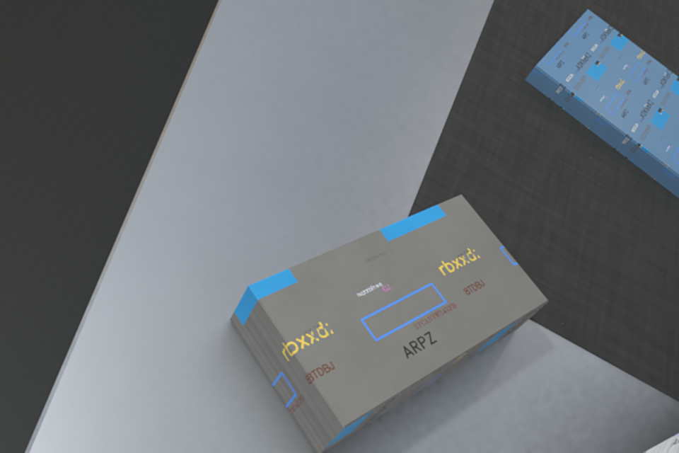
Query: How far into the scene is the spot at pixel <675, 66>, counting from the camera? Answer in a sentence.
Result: The range from the camera to the spot at pixel <675, 66> is 78.9 cm.
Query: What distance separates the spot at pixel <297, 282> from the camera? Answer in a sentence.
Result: In camera coordinates, the spot at pixel <297, 282> has a depth of 41 cm.
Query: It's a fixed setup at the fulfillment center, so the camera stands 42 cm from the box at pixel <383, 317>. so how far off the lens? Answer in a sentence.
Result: In camera coordinates, the box at pixel <383, 317> has a depth of 42 cm.
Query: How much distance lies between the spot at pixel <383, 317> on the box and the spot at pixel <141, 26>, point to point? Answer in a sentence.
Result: The straight-line distance between the spot at pixel <383, 317> on the box and the spot at pixel <141, 26> is 144.5 cm.
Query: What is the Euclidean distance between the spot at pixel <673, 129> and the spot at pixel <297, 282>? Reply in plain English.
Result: Straight-line distance, the spot at pixel <673, 129> to the spot at pixel <297, 282>: 43.5 cm.
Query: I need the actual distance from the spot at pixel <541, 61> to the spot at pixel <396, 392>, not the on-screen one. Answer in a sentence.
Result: The Euclidean distance from the spot at pixel <541, 61> to the spot at pixel <396, 392> measures 38.4 cm.
